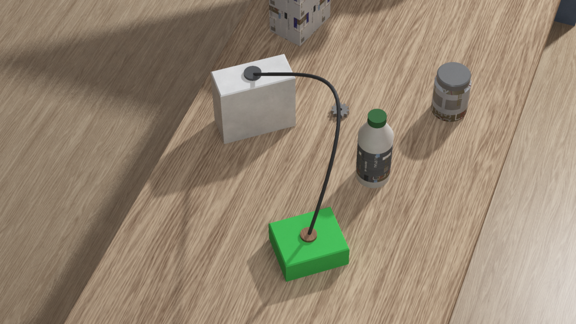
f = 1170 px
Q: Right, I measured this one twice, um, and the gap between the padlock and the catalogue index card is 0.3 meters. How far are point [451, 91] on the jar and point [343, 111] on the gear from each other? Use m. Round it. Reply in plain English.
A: Close to 0.2 meters.
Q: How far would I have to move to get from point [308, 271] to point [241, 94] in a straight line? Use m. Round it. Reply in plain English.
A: I'd say 0.3 meters.
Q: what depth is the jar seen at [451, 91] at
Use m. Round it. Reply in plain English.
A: Depth: 2 meters.
